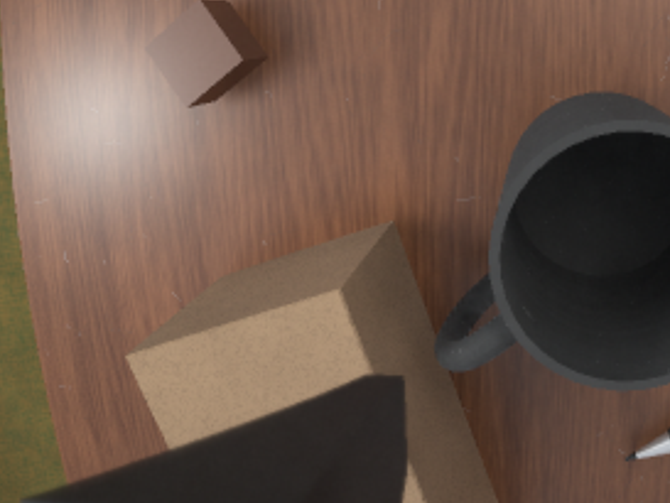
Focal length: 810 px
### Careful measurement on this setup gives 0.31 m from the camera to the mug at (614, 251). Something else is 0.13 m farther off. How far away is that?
0.44 m.

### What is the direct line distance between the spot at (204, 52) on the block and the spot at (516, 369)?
0.183 m.

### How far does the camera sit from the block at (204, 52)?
0.304 m.

